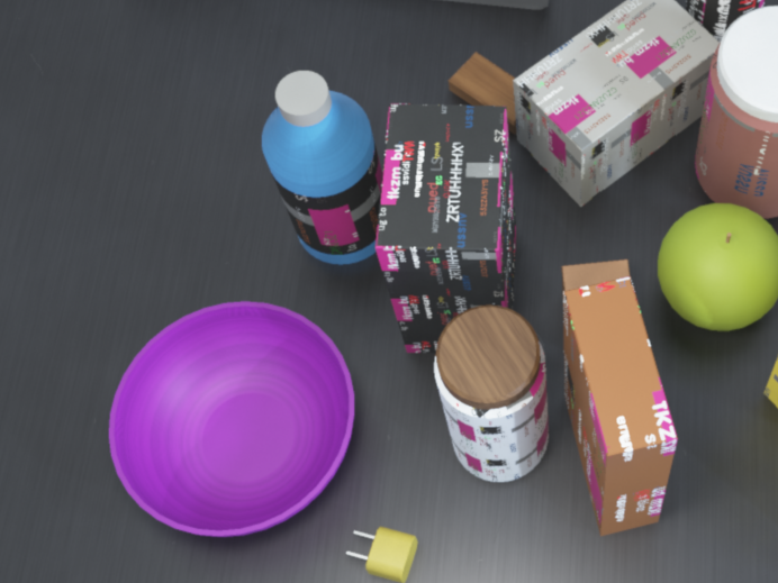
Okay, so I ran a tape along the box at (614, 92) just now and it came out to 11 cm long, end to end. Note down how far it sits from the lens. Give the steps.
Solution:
Physical span = 11.0 cm, as given
Endpoints: (531, 154), (702, 26)
Span in pixels = √((702 − 531)² + (154 − 26)²) = 214 px
Focal length ≈ 1360 px
Depth = focal length × physical span / span in pixels = 1360 × 11.0 / 214 = 69.9 cm
